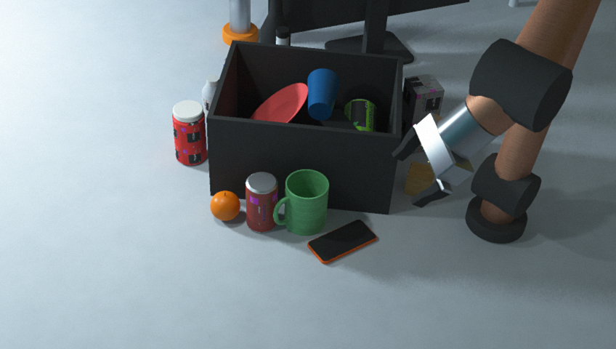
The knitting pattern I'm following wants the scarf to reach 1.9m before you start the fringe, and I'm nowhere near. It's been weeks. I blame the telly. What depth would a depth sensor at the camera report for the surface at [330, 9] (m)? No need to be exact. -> 2m
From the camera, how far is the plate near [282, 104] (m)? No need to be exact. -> 1.8m
